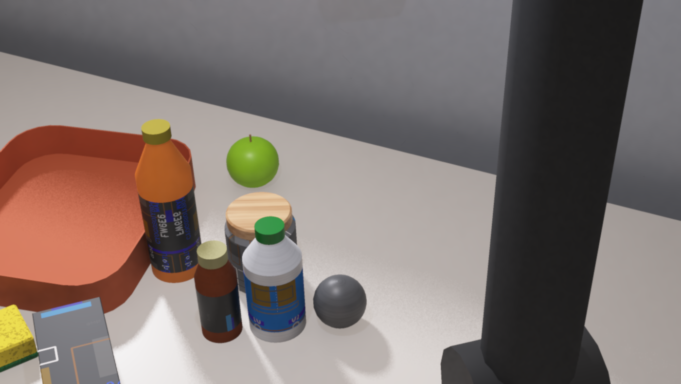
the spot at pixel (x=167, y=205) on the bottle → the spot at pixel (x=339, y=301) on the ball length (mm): 212
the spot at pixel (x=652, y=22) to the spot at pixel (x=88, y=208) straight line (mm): 712
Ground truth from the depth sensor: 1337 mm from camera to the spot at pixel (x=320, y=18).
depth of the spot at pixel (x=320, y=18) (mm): 1337
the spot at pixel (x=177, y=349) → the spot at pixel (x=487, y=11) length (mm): 553
